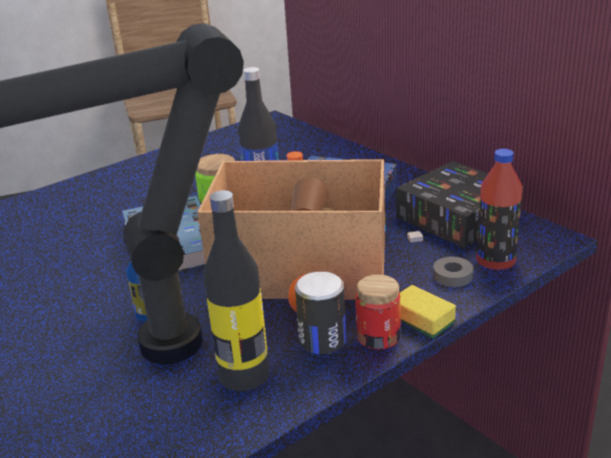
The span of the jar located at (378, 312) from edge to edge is 7 cm.
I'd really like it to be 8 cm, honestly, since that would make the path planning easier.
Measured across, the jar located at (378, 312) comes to 7 cm.
